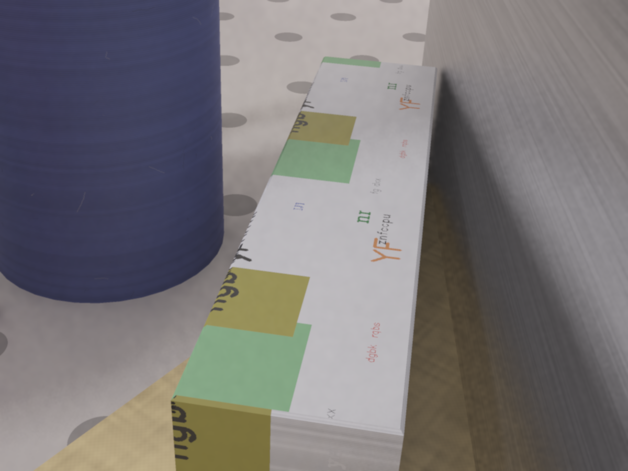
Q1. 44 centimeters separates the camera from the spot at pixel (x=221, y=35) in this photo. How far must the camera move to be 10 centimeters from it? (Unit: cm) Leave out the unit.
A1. 34

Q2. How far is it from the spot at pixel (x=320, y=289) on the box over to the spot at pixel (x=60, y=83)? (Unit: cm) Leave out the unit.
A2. 8

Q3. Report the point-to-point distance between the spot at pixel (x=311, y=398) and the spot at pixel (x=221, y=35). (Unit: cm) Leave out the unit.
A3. 33

